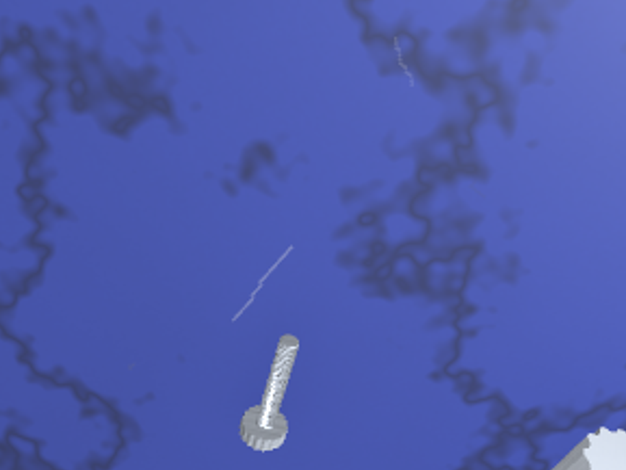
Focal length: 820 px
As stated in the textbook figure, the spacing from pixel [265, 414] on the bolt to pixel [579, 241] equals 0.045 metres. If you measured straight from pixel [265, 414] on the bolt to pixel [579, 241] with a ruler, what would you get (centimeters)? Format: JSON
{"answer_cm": 4.5}
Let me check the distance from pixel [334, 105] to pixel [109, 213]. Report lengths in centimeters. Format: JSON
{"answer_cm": 3}
